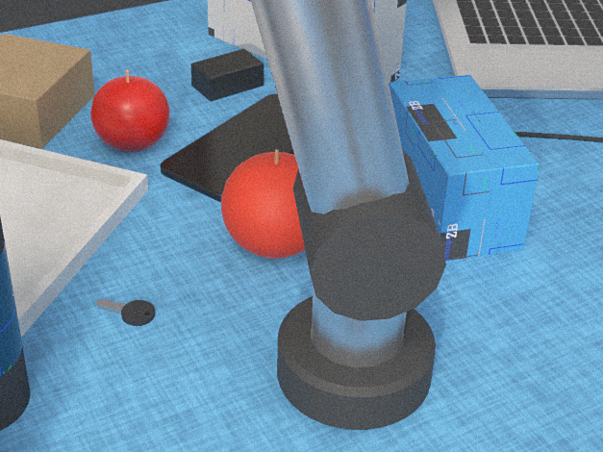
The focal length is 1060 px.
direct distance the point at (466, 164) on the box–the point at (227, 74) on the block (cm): 28.2
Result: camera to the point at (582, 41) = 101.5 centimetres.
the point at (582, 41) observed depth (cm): 101.5
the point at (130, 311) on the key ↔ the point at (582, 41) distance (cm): 54.9
